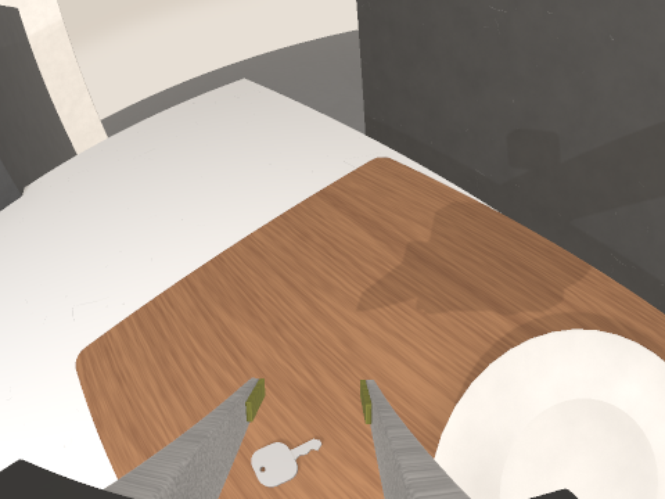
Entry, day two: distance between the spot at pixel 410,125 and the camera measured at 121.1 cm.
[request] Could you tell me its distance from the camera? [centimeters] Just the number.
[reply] 121.1
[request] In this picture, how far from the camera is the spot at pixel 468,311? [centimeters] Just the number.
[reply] 36.8
